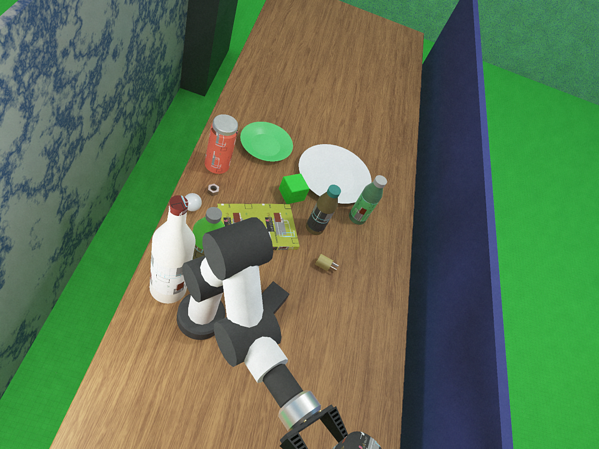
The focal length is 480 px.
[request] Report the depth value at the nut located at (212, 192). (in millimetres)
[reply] 1172 mm
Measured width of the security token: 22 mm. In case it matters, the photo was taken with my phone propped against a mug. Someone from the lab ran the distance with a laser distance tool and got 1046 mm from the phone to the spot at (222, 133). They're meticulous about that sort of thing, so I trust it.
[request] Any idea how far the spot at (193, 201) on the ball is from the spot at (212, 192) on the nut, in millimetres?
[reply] 71 mm
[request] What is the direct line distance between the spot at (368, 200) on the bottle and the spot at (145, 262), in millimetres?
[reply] 511 mm
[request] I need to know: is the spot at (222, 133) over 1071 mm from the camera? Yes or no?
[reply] No
